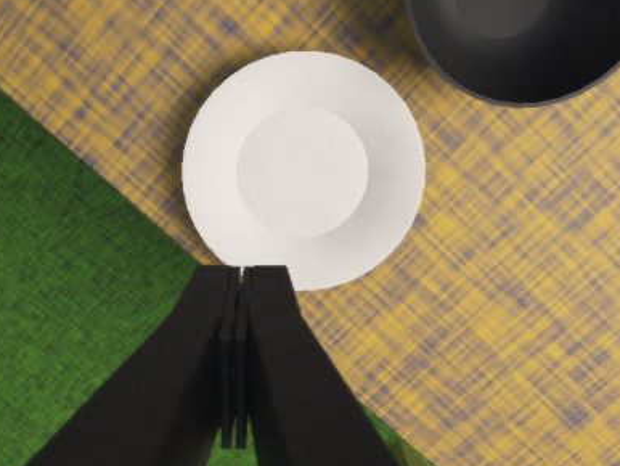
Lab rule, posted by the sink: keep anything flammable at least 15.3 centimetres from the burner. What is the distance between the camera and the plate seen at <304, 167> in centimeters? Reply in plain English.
The camera is separated from the plate seen at <304, 167> by 38.4 centimetres.
